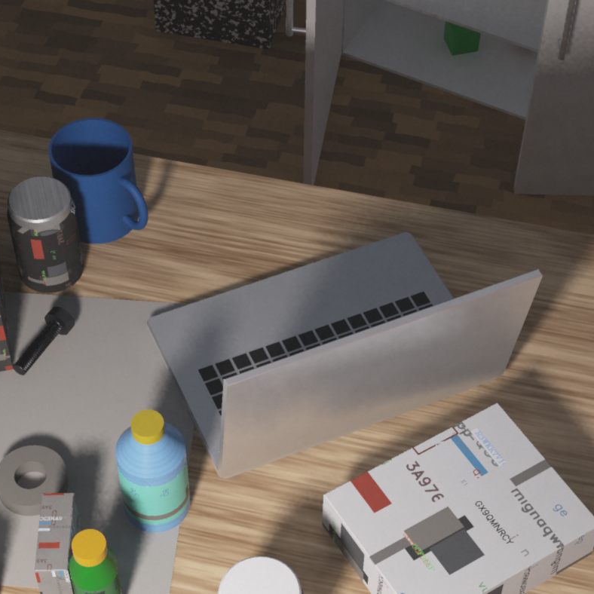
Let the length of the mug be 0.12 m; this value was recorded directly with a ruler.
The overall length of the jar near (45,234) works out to 0.11 m.
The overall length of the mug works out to 0.12 m.
